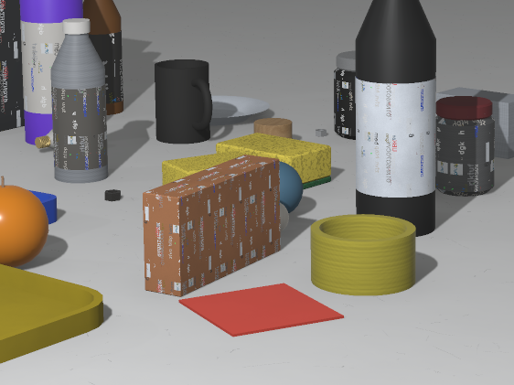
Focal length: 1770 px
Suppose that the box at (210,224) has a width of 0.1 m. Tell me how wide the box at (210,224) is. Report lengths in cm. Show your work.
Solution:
Real size ≈ 10.0 cm (as stated)
There's nothing to calculate: the width is 10.0 cm.
